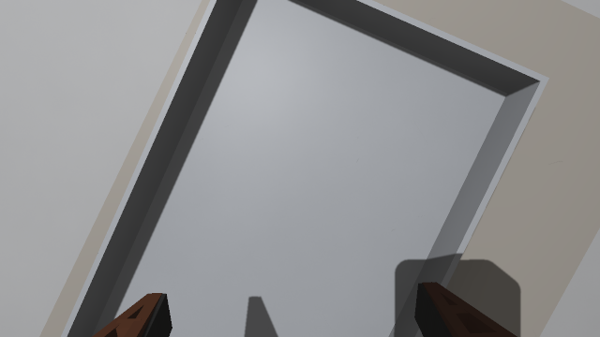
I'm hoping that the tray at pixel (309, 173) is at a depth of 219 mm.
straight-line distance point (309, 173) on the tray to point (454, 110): 82 mm
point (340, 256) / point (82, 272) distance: 145 mm
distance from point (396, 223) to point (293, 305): 70 mm
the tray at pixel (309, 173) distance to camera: 193 mm
